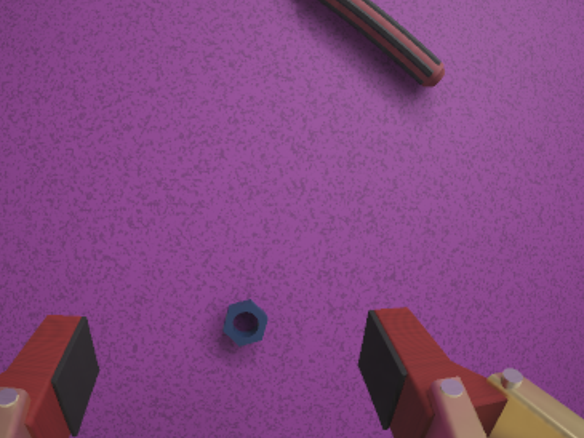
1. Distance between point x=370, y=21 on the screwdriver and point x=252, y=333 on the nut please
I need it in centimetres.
13.9 centimetres
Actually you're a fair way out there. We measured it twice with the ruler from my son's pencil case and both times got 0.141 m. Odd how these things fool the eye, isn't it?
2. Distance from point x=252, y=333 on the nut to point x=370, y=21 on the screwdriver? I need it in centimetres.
14.1 centimetres
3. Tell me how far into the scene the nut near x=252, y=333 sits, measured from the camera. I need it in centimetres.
16.3 centimetres
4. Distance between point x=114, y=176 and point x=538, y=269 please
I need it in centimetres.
21 centimetres
